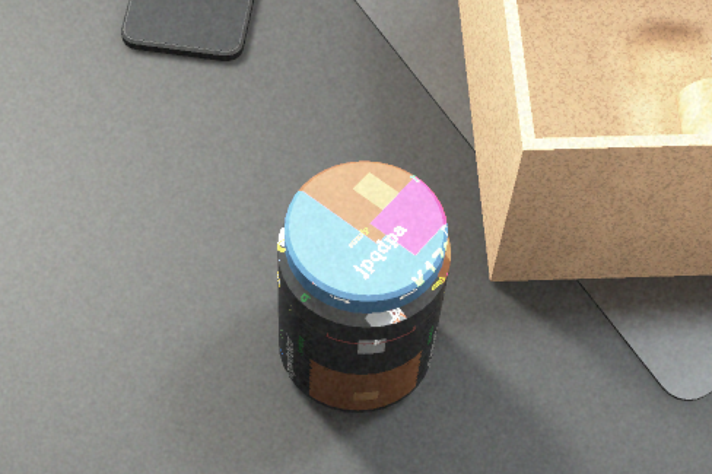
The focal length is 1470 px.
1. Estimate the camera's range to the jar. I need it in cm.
Close to 62.7 centimeters.
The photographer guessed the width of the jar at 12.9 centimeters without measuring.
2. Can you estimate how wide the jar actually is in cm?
Just about 7.5 centimeters.
